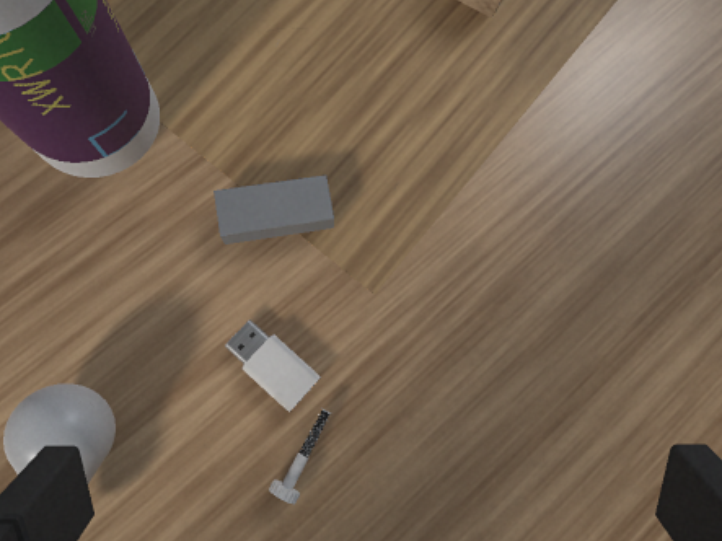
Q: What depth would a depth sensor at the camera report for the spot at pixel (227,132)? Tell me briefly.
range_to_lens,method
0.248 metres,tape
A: Depth: 0.248 metres.
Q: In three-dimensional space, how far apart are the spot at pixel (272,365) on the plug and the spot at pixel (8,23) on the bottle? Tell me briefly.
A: I get 0.14 metres.
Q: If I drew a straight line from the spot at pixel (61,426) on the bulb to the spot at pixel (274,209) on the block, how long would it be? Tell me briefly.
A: It comes to 0.114 metres.
